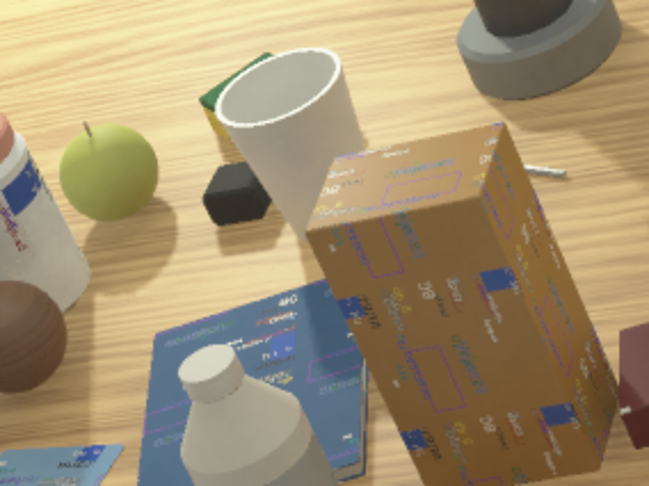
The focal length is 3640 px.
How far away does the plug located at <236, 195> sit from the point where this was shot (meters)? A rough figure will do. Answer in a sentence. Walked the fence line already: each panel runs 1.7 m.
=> It's 2.2 m away.
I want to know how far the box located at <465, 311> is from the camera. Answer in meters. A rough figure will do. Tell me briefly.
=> Roughly 1.8 m.
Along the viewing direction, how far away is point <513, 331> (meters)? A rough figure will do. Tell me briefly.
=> 1.8 m or so.
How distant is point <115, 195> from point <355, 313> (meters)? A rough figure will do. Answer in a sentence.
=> They're about 0.4 m apart.
